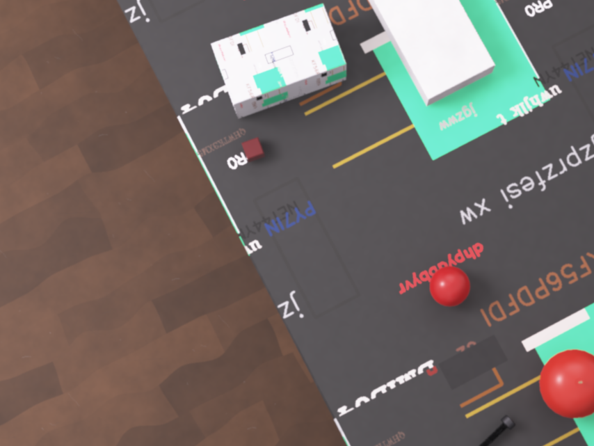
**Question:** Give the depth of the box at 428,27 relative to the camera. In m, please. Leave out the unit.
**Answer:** 1.5

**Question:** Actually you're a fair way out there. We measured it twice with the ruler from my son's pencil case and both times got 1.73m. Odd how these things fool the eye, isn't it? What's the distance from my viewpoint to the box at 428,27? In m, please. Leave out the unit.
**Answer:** 1.73

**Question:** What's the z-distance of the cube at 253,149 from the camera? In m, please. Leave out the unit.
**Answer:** 1.73

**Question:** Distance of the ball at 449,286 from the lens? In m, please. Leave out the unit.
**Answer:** 1.67

